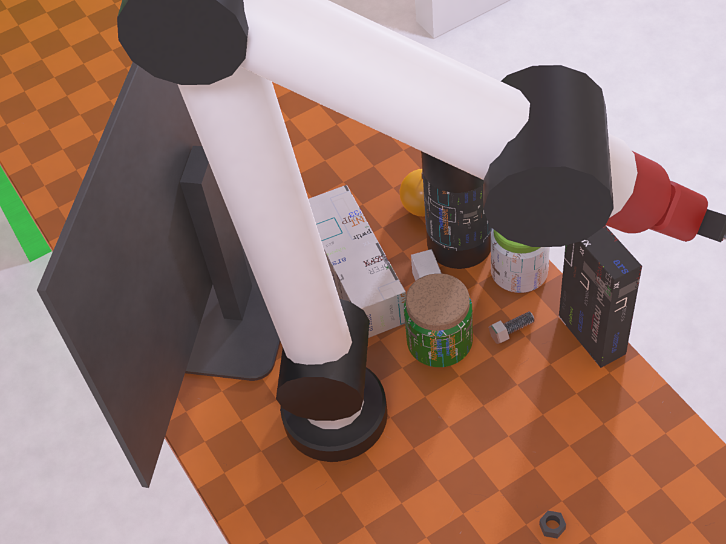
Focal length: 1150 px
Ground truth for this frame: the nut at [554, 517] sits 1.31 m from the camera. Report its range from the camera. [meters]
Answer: 1.31 m
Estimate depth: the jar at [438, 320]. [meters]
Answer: 1.38 m
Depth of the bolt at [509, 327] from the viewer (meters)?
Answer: 1.46 m
